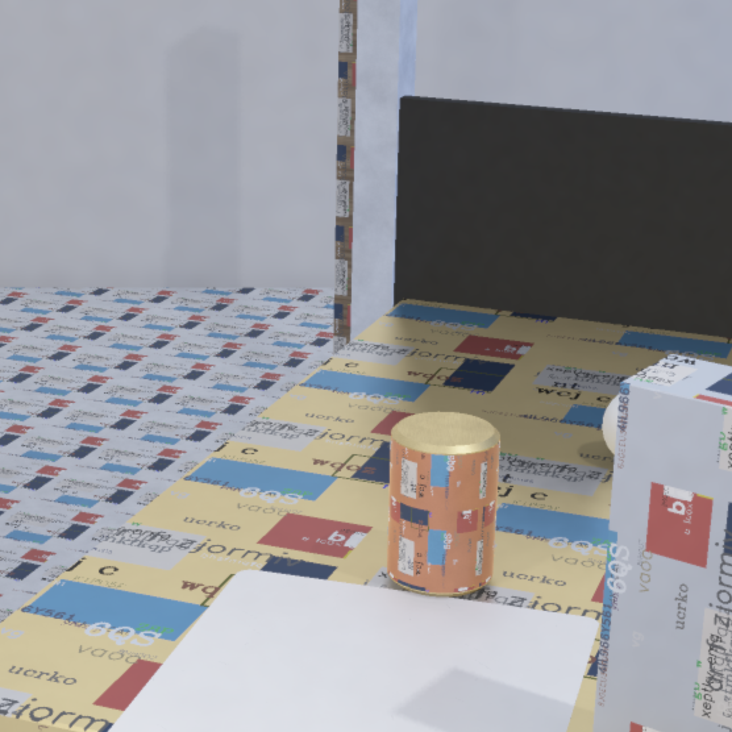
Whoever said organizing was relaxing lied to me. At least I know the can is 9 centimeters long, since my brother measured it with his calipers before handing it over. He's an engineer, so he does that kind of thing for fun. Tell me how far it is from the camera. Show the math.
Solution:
Real size = 9.0 cm (as stated)
Edges: (437, 595), (447, 412)
Apparent size = √((447 - 437)² + (595 - 412)²) = 183 px
Focal length ≈ 1650 px
Distance from the camera = focal length × real size / apparent size = 1650 × 9.0 / 183 = 81.1 cm
